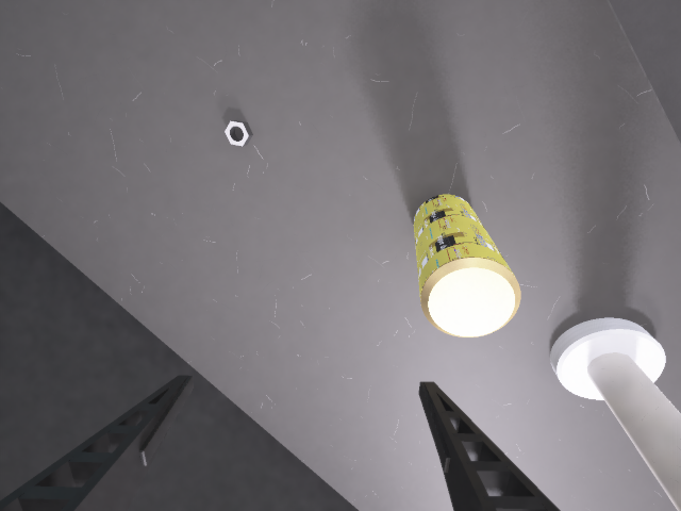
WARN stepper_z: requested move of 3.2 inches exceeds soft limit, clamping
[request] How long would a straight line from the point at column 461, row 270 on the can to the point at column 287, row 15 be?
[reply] 9.1 inches.
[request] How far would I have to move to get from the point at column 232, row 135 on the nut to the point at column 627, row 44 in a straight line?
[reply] 11.9 inches.
